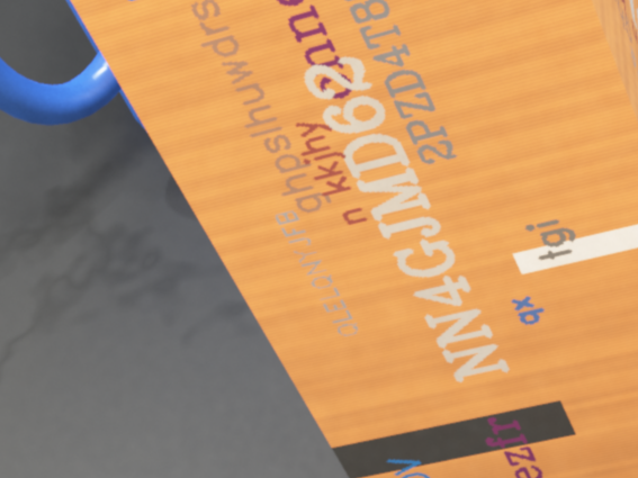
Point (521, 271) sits 300 millimeters from the camera.
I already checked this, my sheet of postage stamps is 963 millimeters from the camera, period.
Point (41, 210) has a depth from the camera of 509 millimeters.
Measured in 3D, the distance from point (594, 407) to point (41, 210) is 224 millimeters.
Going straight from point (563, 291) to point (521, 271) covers 8 millimeters.
